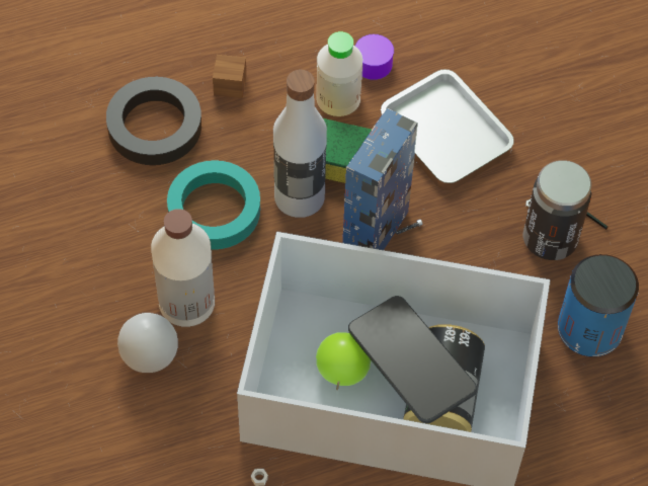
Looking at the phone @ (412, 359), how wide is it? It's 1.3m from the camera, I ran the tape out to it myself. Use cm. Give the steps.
Distance = 130.0 cm (your figure)
Edges: (387, 379), (437, 338)
Apparent size = sqrt((437 - 387)^2 + (379 - 338)^2) = 65 px
Focal length ≈ 1680 px
True size = distance * apparent size / focal length = 130.0 * 65 / 1680 = 5.0 cm
